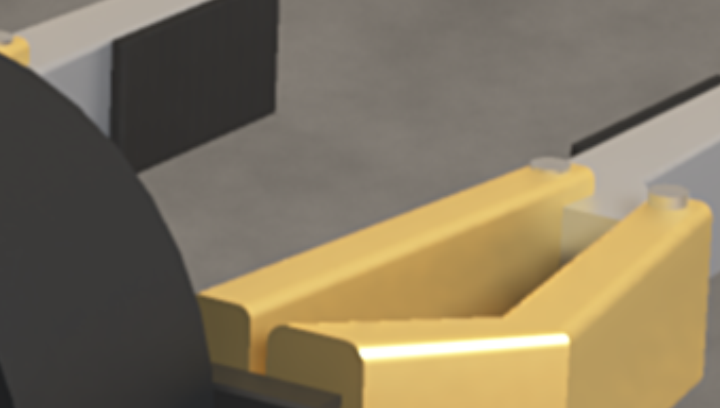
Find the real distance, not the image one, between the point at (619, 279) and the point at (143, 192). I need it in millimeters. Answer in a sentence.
They're about 55 millimetres apart.

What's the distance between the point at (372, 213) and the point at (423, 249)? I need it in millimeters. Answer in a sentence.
It's about 1711 millimetres.

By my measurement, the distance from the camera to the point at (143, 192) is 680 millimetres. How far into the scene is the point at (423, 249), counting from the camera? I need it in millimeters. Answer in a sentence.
The depth is 708 millimetres.

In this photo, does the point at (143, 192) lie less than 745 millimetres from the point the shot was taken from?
Yes.

